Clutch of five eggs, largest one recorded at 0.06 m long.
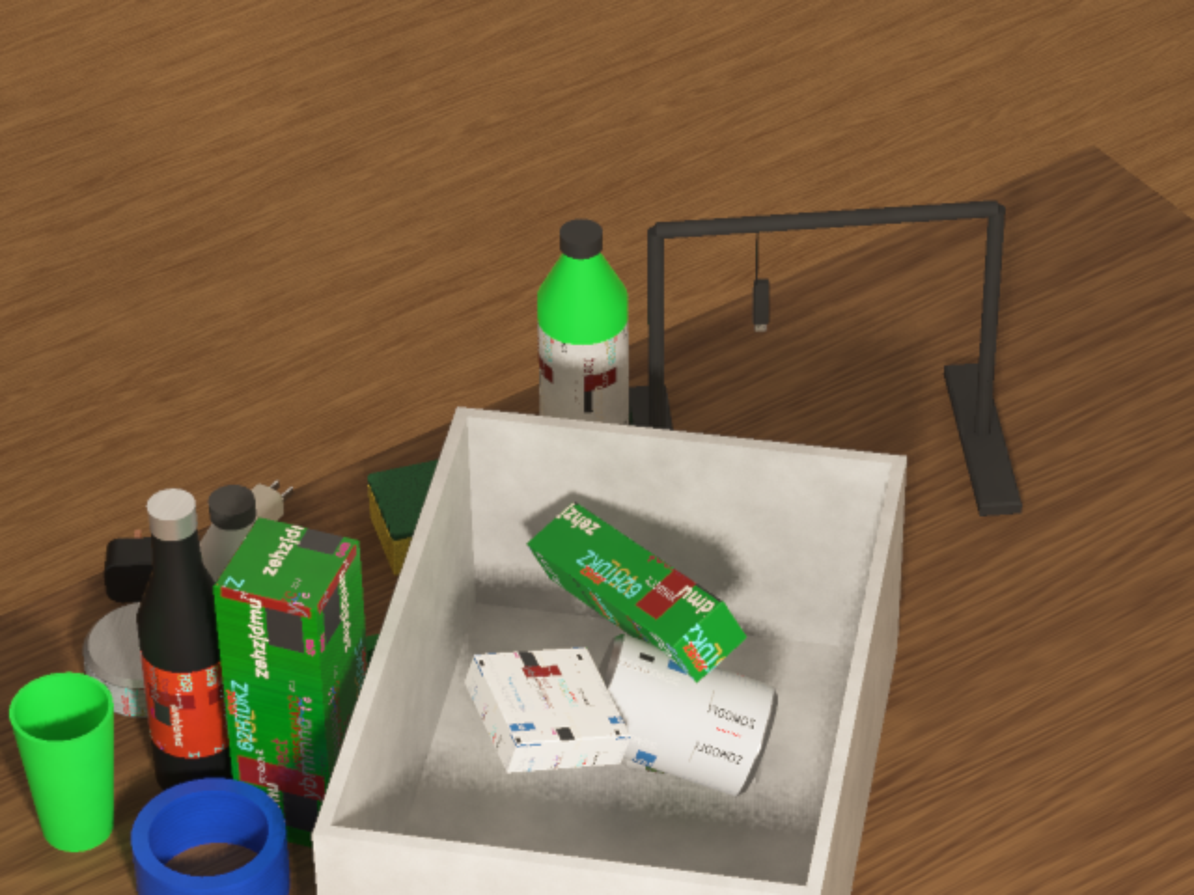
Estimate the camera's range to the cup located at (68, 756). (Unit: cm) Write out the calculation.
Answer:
Actual size ≈ 11.6 cm
Endpoints: (61, 674), (61, 849)
Apparent size = 849 − 674 = 175 px
Focal length ≈ 3900 px
Depth = focal length × actual size ÷ apparent size = 3900 × 11.6 ÷ 175 = 258.5 cm
